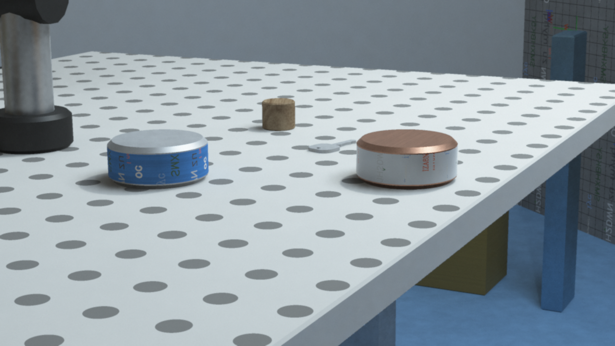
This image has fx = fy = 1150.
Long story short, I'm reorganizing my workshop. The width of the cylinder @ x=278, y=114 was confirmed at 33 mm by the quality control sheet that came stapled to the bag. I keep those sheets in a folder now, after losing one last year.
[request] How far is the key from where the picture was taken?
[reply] Seen from the camera, the key lies at a depth of 1086 mm.
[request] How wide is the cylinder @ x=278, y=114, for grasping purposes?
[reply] The width of the cylinder @ x=278, y=114 is 33 mm.
